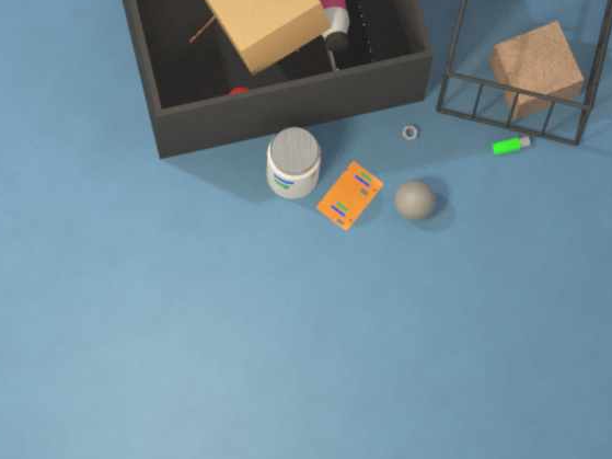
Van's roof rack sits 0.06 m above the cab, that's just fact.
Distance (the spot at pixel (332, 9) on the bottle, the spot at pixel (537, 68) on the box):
0.3 m
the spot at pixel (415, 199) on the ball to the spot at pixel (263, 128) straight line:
0.23 m
